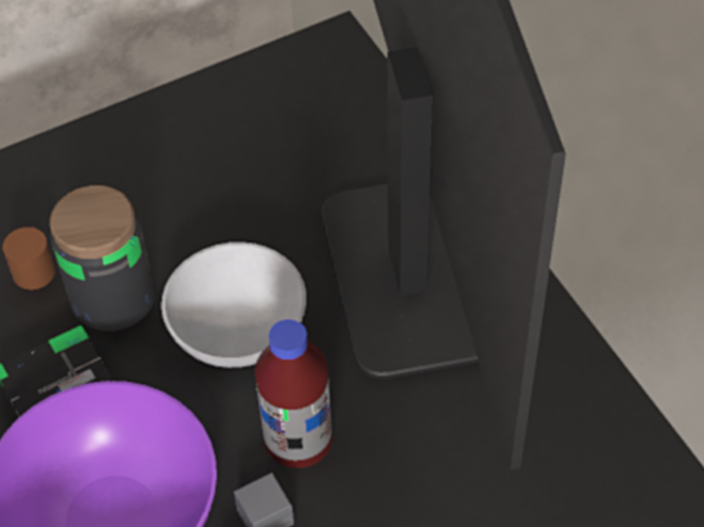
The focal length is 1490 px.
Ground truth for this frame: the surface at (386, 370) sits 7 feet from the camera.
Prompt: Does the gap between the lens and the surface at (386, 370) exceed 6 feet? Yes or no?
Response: yes

